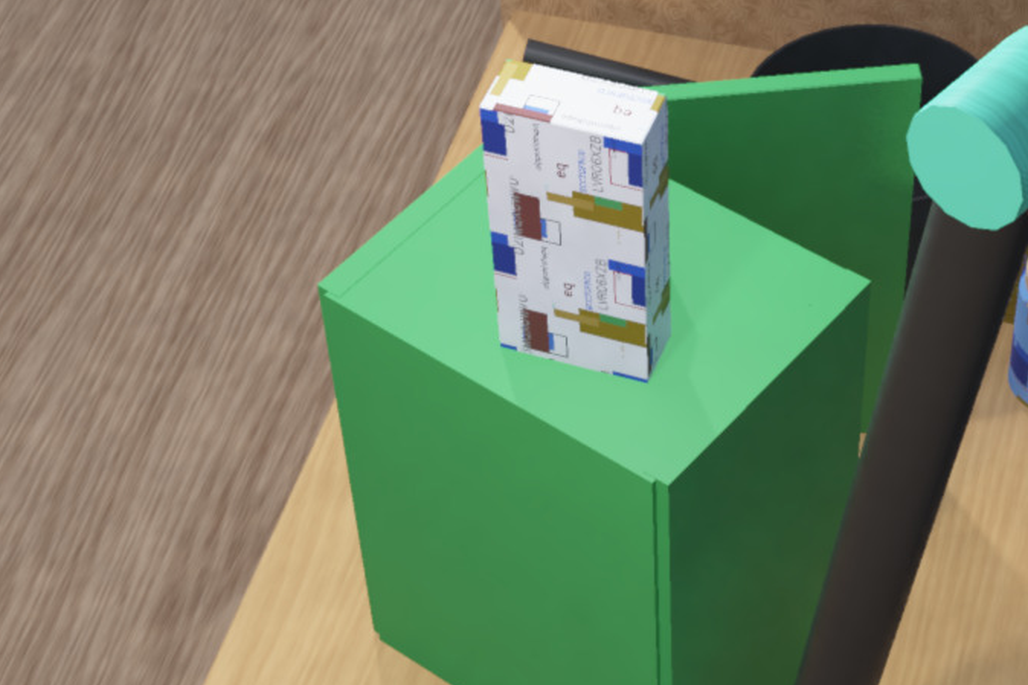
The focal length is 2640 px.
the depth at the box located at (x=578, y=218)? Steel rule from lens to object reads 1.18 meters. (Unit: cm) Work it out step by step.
Depth = 118.0 cm (your figure)
Answer: 118.0 cm
